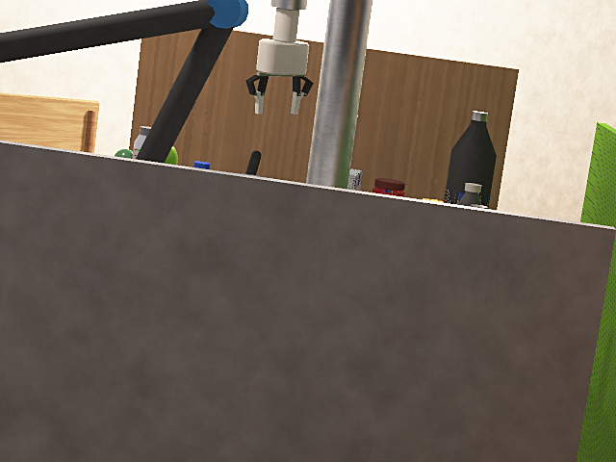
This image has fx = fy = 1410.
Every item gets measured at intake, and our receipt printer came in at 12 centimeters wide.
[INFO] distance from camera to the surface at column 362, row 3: 216 centimeters.
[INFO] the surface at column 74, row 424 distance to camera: 166 centimeters.
